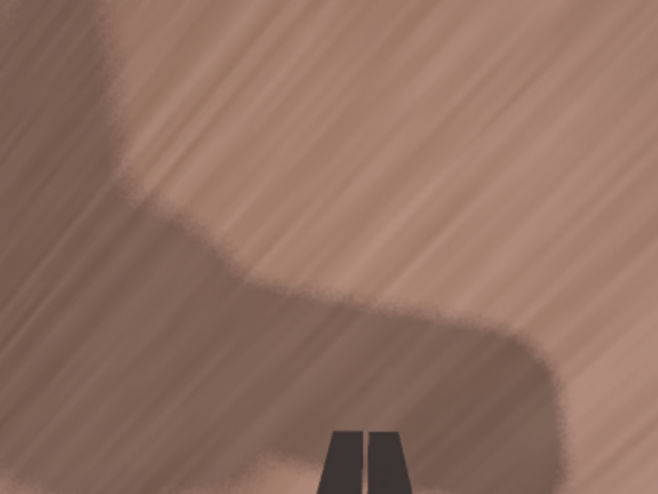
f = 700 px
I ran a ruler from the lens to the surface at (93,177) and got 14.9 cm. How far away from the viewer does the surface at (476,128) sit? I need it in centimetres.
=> 11.9 cm
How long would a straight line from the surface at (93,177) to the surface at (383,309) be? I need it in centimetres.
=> 6.9 cm
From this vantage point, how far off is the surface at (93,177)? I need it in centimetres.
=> 14.9 cm
